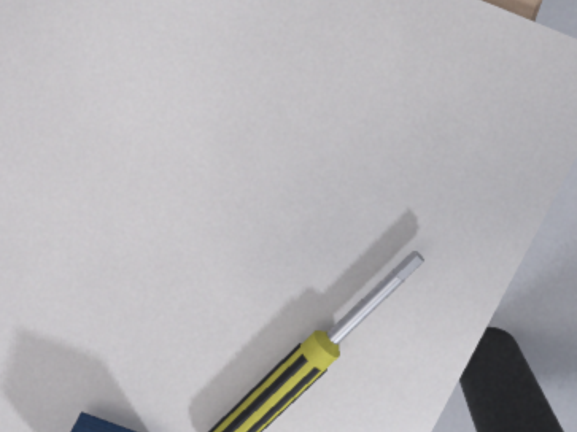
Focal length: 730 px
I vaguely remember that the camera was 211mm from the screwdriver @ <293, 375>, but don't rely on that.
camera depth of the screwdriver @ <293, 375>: 253mm
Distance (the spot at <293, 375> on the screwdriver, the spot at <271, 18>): 119mm
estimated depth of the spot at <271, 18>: 228mm
